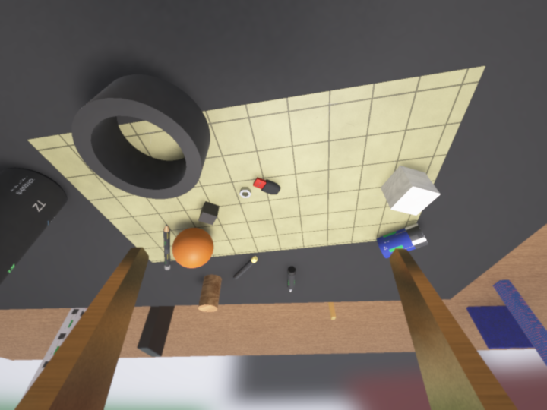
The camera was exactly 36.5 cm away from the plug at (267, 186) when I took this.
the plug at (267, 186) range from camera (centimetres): 36.5
